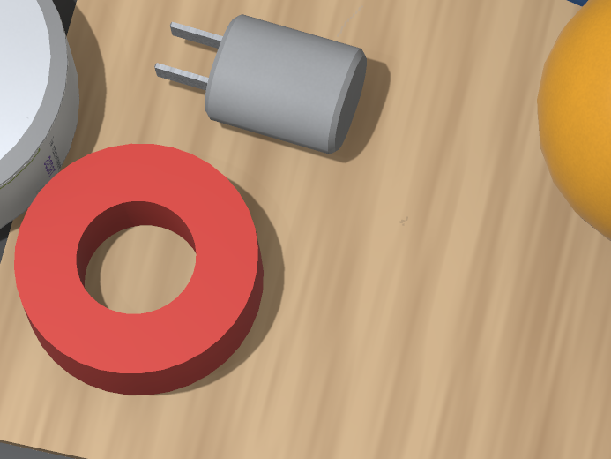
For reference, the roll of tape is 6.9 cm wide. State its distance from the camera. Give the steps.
Physical size = 6.9 cm, as given
Edges: (24, 308), (255, 230)
Size in pixels = sqrt((255 - 24)^2 + (308 - 230)^2) = 244 px
Focal length ≈ 3940 px
Depth = focal length * physical size / size in pixels = 3940 * 6.9 / 244 = 111.4 cm
